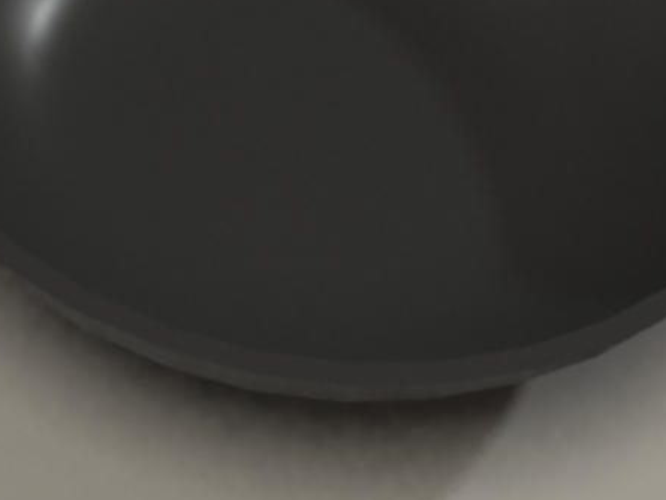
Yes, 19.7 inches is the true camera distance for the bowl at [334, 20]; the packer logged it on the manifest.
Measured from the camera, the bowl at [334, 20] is 19.7 inches away.
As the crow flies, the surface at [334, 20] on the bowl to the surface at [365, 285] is 2.2 inches.
